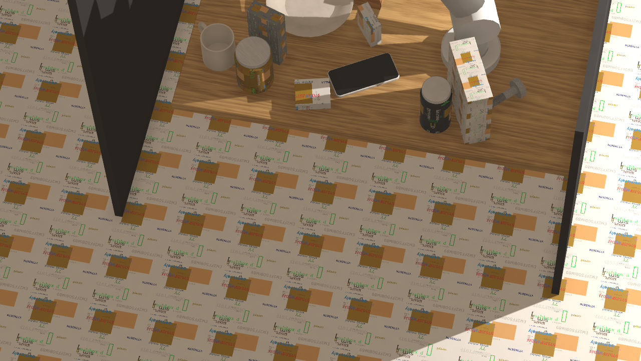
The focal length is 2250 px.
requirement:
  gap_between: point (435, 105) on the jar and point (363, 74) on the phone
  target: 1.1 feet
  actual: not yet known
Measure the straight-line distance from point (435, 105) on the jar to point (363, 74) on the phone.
0.8 feet
